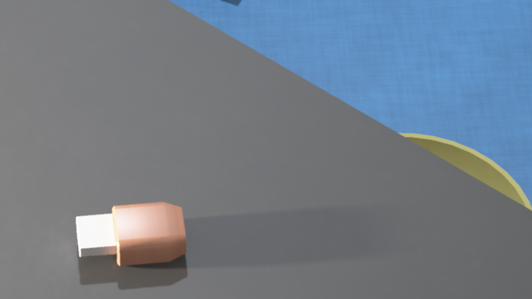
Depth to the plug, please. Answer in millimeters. 684
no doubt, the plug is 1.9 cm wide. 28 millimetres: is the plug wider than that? nope
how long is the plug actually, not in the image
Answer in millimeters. 33
